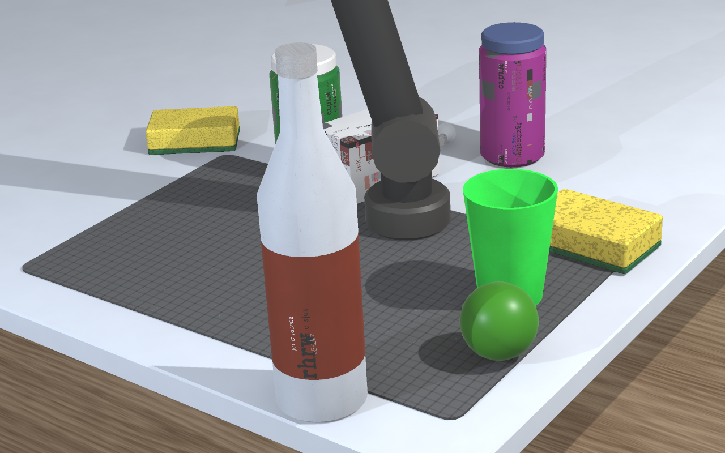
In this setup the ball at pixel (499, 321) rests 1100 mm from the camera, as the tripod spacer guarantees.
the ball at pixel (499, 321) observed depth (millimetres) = 1100
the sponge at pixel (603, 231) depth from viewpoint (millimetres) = 1267
